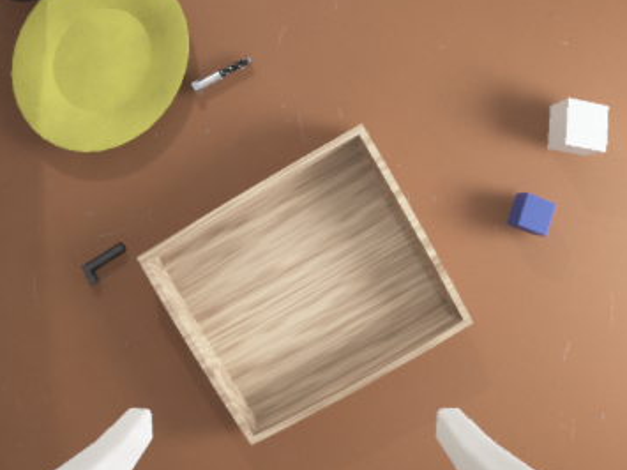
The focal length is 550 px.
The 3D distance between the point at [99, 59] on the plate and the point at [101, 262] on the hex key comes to 182mm.
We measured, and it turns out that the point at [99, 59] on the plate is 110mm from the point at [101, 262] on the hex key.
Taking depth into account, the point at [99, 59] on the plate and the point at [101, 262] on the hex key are 110mm apart.
